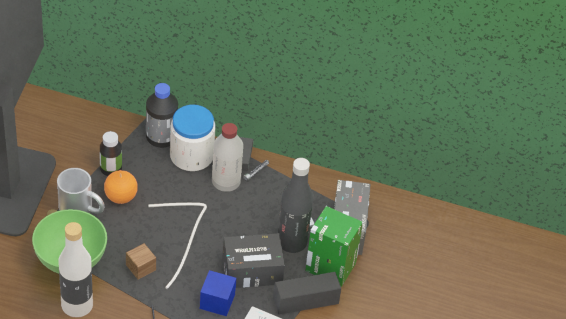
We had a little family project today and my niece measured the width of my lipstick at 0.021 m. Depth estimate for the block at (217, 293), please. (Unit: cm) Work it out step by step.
Real span: about 6.2 cm
Endpoints: (202, 288), (233, 297)
Span in the image = sqrt((233 - 202)^2 + (297 - 288)^2) = 32 px
Focal length: about 1620 px
Distance from the camera = focal length * real span / span in the image = 1620 * 6.2 / 32 = 313.9 cm
